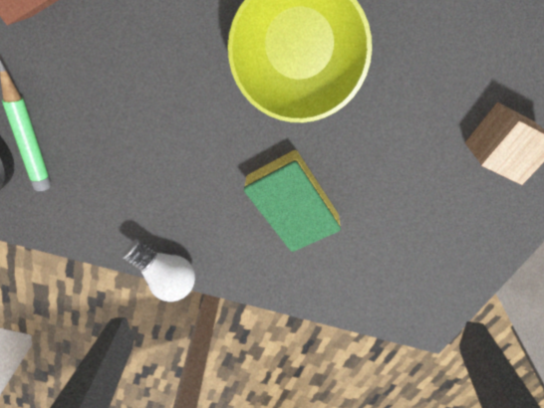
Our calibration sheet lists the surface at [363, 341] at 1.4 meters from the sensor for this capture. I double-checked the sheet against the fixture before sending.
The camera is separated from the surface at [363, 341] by 1.4 meters.
